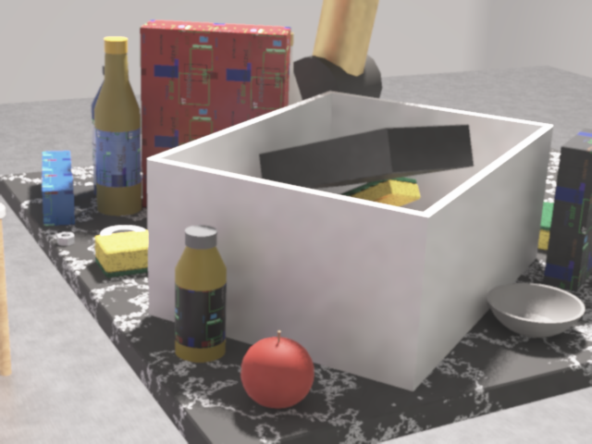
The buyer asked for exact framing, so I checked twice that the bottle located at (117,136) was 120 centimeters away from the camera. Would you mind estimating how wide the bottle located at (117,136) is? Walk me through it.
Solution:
Depth = 120.0 cm, as given
Opposite edges: (94, 126), (139, 125)
Apparent size = √((139 − 94)² + (126 − 125)²) = 45 px
Focal length ≈ 1000 px
True size = depth × apparent size ÷ focal length = 120.0 × 45 ÷ 1000 = 5.4 cm
